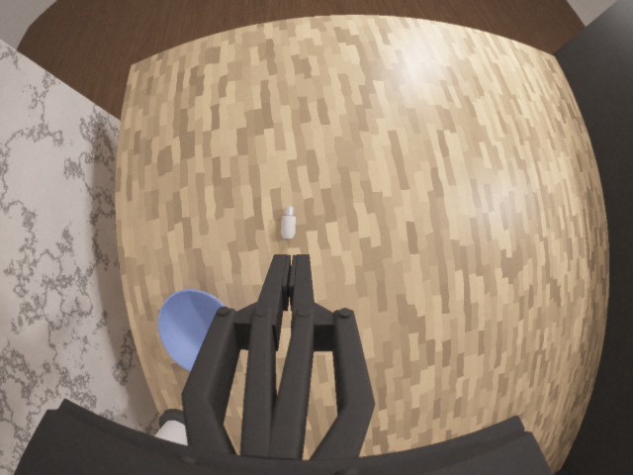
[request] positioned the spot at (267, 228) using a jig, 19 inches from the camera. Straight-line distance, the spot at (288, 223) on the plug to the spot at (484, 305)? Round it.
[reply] 18 inches
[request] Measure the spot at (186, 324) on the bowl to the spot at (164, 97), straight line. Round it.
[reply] 21 inches
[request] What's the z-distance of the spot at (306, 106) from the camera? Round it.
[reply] 19 inches
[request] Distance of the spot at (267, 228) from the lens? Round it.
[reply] 19 inches
